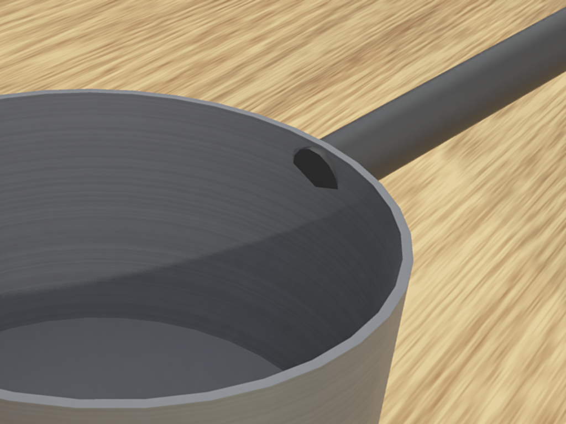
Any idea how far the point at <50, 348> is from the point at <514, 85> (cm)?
approximately 19.1 cm

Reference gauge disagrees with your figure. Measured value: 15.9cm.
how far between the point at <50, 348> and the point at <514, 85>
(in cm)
15.9 cm

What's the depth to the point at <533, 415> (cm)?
approximately 35.2 cm

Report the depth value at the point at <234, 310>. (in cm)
approximately 35.8 cm

